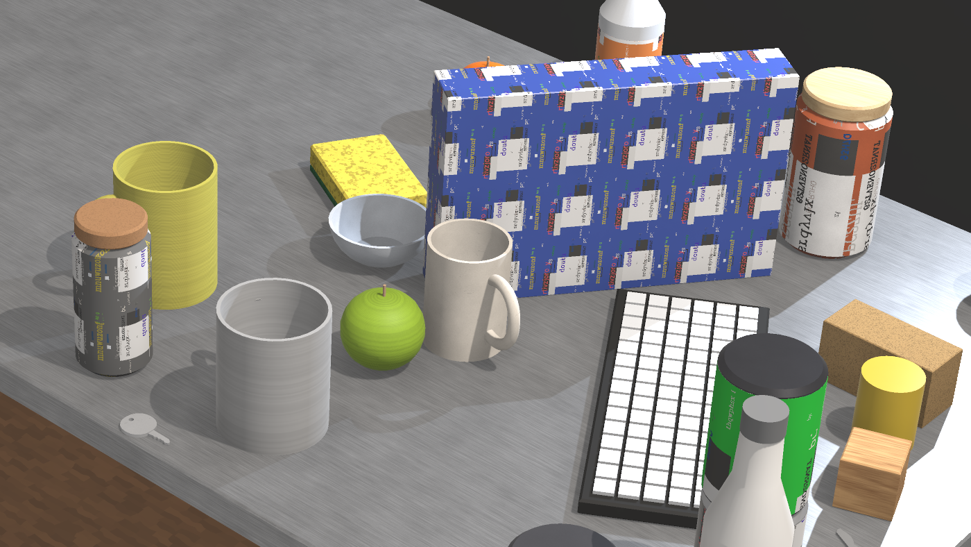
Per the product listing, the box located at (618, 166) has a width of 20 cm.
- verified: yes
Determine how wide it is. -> 20 cm
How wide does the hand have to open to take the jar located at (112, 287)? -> 6 cm
